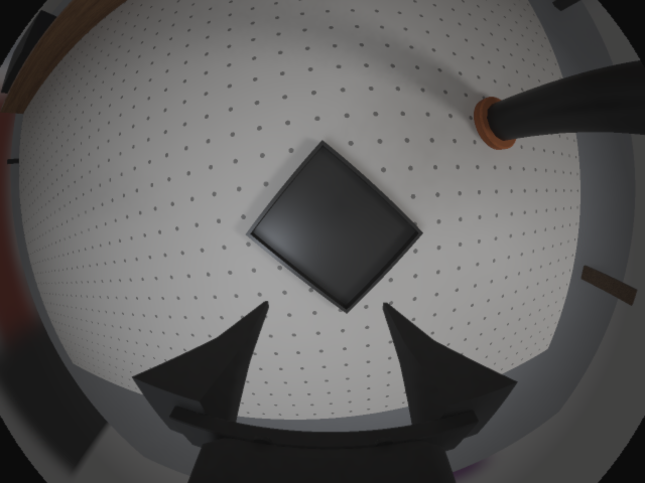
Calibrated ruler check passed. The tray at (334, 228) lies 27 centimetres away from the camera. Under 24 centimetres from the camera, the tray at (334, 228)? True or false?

false

